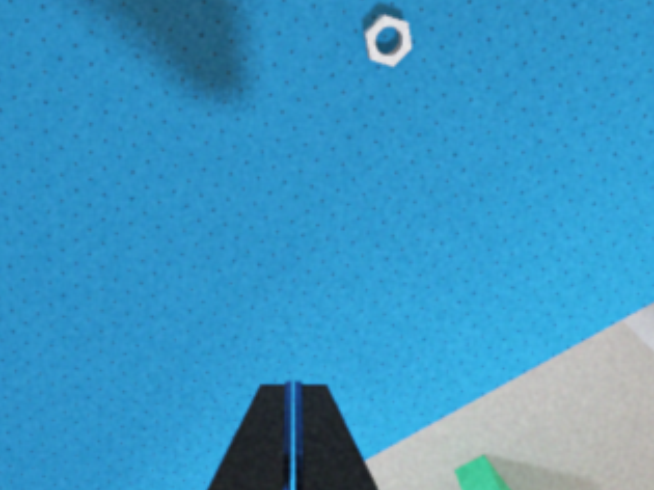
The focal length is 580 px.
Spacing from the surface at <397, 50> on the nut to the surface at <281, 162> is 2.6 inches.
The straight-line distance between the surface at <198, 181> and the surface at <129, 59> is 2.2 inches.
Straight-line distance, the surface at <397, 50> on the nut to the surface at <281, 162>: 2.6 inches.
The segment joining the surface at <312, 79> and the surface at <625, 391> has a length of 58.8 inches.
